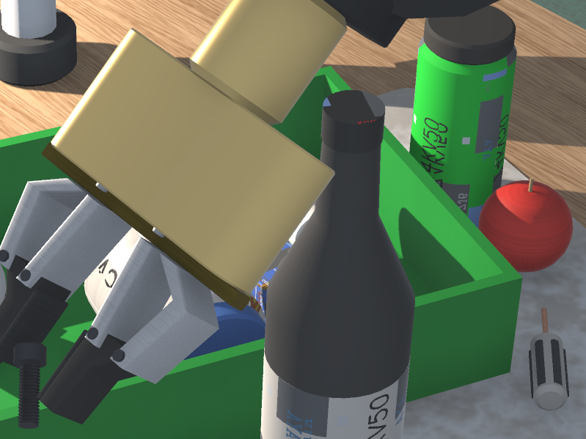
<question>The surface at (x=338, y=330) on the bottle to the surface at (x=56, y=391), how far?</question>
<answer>They're about 300 millimetres apart.</answer>
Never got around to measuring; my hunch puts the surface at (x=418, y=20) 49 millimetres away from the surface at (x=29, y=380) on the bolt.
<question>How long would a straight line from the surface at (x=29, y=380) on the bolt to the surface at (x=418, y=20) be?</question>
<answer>About 936 millimetres apart.</answer>
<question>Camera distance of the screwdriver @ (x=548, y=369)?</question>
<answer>Approximately 1300 millimetres.</answer>
